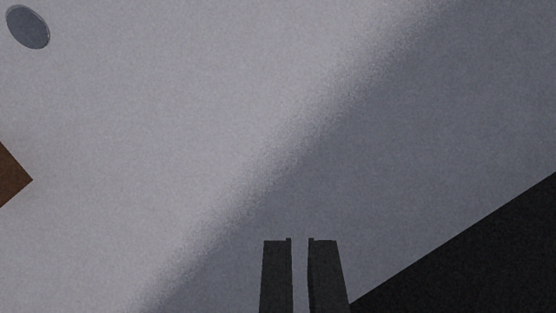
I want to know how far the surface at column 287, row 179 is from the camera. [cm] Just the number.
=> 20.9
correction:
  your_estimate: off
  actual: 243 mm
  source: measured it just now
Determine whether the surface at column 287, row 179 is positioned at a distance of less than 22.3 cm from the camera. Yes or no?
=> no
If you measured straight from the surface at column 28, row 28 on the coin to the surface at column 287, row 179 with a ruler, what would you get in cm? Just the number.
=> 19.6
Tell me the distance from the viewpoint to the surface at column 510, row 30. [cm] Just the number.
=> 18.1
